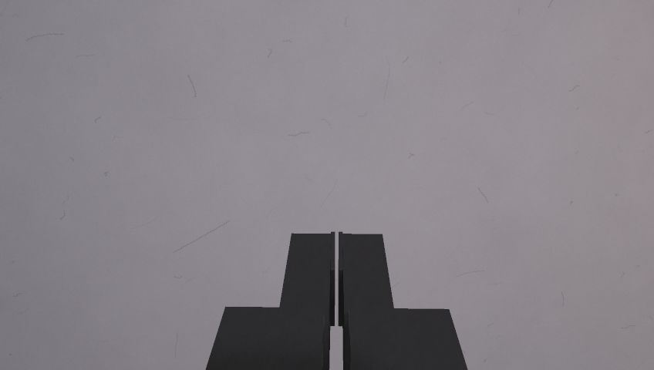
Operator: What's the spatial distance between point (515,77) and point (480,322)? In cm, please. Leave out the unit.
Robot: 14.3
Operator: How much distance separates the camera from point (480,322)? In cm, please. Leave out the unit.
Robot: 26
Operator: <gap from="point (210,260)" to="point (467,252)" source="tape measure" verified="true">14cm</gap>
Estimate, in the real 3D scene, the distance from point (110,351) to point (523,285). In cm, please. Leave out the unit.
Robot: 23.5
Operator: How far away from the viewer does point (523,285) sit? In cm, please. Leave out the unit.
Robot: 25.4
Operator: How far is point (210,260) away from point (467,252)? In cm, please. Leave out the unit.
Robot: 14
